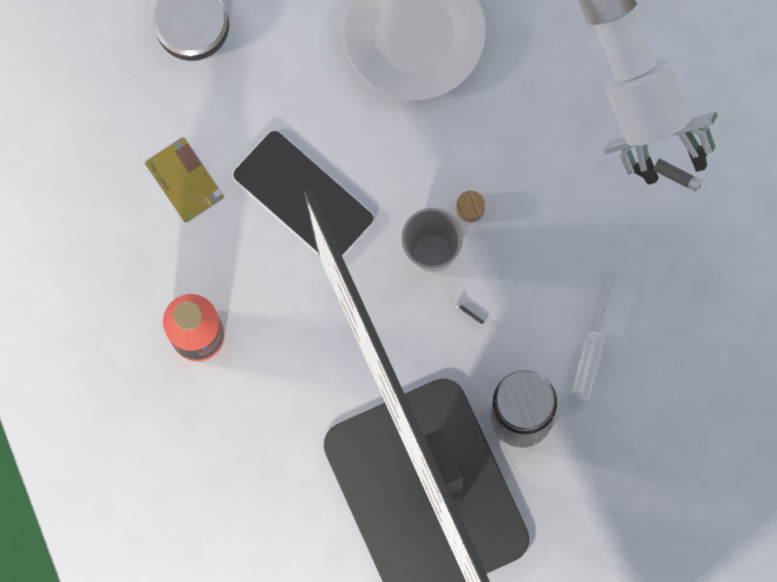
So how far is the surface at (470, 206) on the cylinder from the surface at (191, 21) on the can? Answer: That's roughly 0.38 m.
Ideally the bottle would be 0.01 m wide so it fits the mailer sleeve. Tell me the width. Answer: It measures about 0.06 m.
